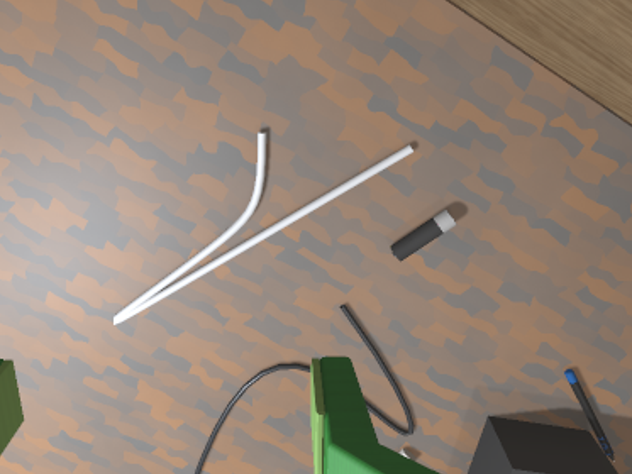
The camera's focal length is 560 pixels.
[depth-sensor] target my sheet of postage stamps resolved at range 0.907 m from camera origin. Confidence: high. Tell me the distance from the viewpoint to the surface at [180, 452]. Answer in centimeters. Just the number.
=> 50.8
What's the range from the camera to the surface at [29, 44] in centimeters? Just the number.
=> 37.3
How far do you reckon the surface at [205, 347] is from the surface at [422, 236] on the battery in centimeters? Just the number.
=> 20
